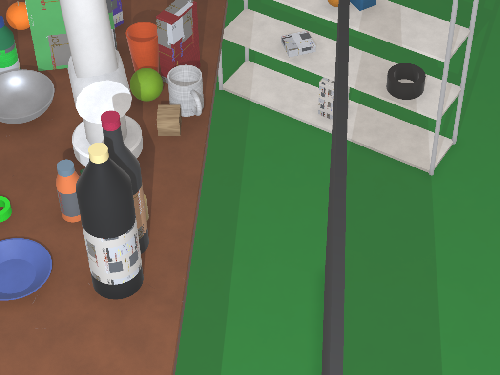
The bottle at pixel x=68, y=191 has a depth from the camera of 1.99 m.
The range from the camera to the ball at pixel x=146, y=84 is 2.22 m.
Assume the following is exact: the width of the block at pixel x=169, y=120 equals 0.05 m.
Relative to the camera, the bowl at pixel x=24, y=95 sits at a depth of 2.43 m.
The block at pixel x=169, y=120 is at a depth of 2.31 m.
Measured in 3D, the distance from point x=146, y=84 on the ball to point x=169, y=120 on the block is 0.11 m.
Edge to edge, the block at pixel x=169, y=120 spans 0.05 m.
